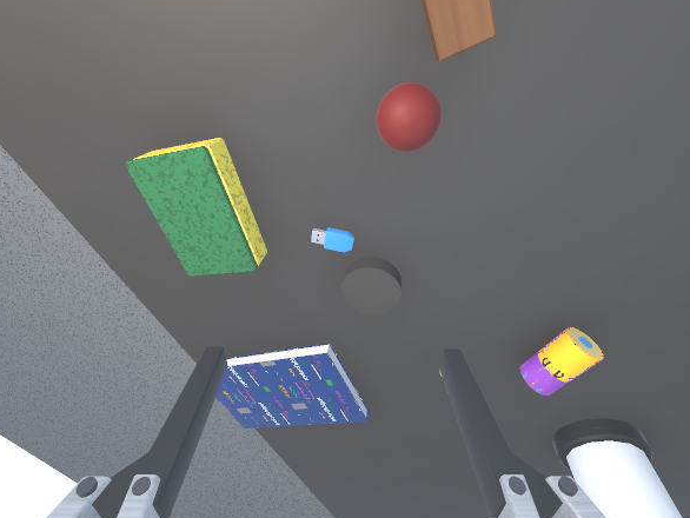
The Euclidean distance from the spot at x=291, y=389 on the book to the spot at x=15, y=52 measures 0.392 m.
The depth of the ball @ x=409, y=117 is 0.176 m.
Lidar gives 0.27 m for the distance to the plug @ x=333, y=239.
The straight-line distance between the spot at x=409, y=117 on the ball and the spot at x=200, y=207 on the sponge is 0.169 m.
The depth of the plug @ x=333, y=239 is 0.27 m.
